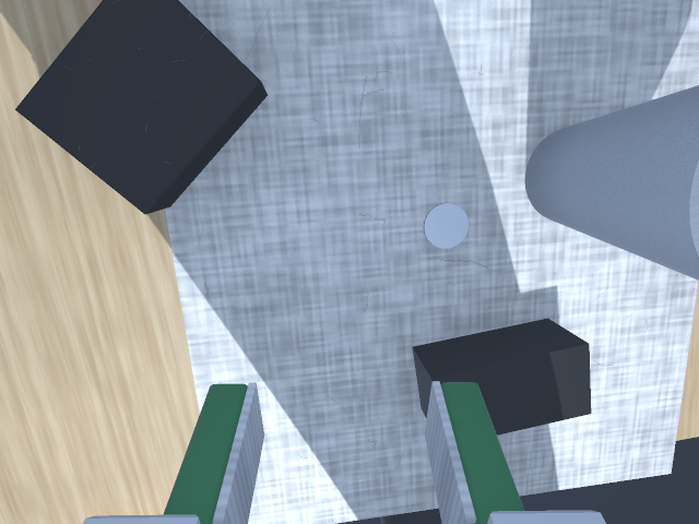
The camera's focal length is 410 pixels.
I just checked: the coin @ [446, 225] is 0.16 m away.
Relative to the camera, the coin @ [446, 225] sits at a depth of 0.16 m.
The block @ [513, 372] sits 0.15 m from the camera.
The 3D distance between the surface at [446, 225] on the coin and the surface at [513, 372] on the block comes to 0.06 m.
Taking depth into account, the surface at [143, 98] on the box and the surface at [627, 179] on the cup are 0.131 m apart.
